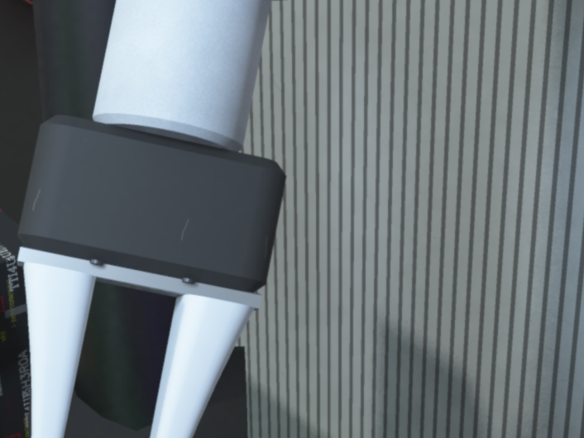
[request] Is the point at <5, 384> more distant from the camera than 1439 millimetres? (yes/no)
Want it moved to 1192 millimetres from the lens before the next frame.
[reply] No
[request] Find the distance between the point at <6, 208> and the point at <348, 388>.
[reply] ~2087 millimetres
